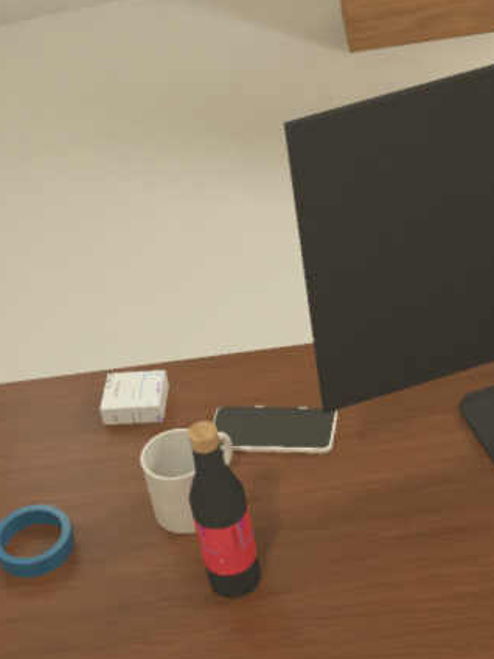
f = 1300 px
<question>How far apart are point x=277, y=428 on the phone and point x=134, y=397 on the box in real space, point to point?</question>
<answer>20 centimetres</answer>
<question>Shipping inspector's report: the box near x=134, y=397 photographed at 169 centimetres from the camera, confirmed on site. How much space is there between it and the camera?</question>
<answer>169 centimetres</answer>
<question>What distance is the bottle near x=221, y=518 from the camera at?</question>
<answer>136 centimetres</answer>
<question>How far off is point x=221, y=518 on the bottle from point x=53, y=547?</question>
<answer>25 centimetres</answer>
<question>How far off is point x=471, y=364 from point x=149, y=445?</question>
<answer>38 centimetres</answer>
